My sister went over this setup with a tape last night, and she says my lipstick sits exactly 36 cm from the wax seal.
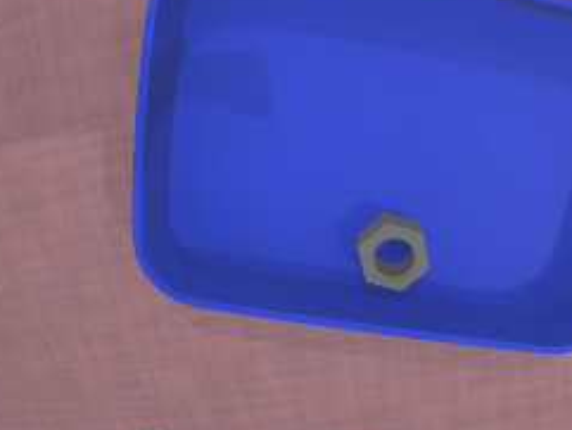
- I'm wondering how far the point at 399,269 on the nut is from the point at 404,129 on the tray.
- 5.6 cm
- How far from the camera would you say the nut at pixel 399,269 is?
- 21.9 cm
